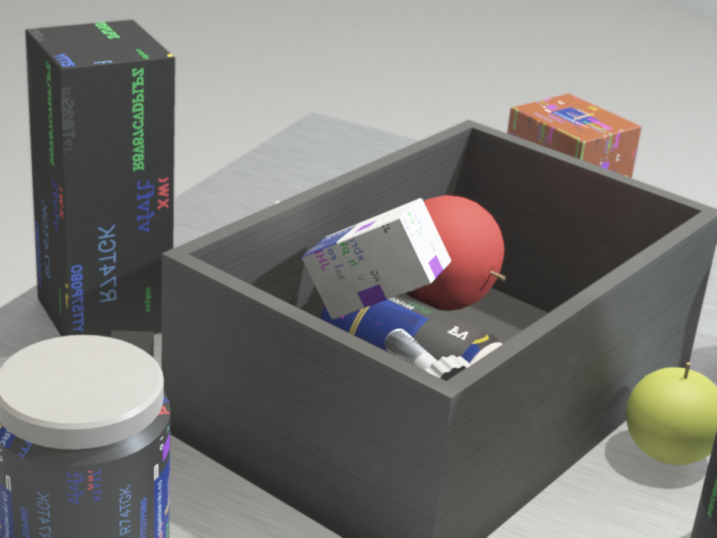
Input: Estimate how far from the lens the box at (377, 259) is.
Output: About 78 cm from the camera.
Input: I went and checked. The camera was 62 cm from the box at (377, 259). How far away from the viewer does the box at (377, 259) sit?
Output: The stated value is 62 cm.
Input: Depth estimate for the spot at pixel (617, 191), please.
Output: The camera is 70 cm from the spot at pixel (617, 191).
